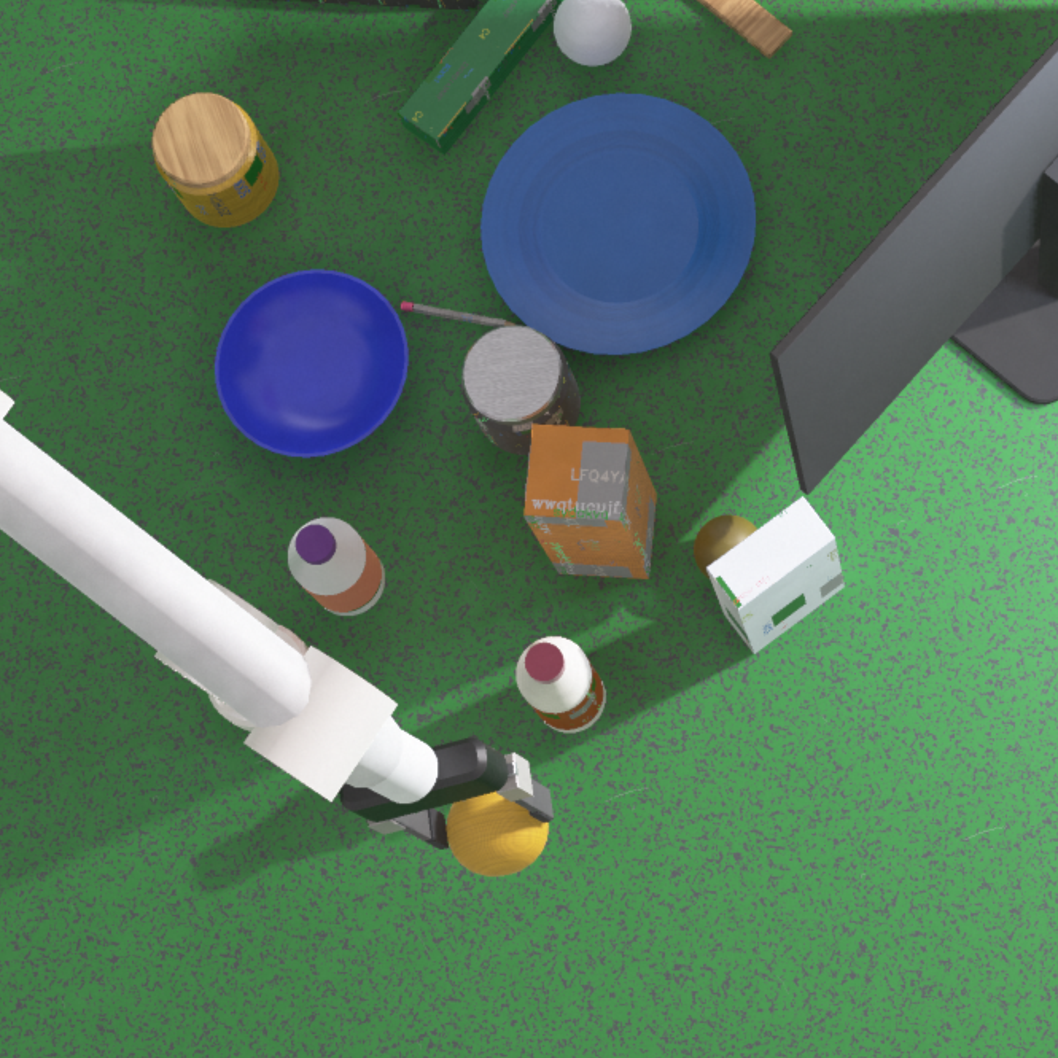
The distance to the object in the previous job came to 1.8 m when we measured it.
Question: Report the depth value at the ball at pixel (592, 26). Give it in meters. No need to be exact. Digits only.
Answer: 2.6

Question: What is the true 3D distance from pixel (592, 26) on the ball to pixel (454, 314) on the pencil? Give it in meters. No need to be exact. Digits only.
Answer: 0.3

